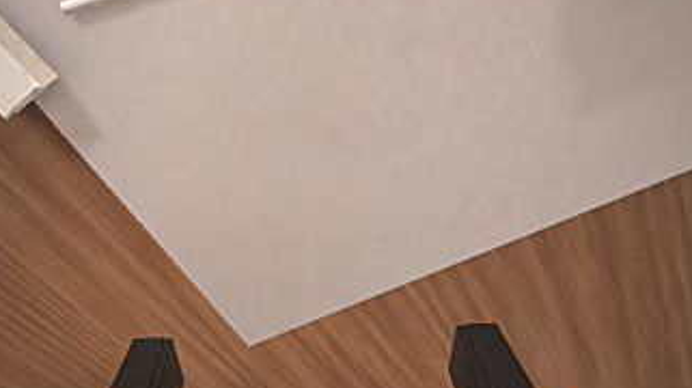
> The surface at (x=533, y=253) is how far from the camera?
Relative to the camera, the surface at (x=533, y=253) sits at a depth of 29.2 cm.
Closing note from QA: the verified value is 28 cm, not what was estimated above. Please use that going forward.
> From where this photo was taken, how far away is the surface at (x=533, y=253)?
The camera sees the surface at (x=533, y=253) at a depth of 28 cm.
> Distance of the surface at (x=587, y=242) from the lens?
The surface at (x=587, y=242) is at a depth of 27.9 cm.
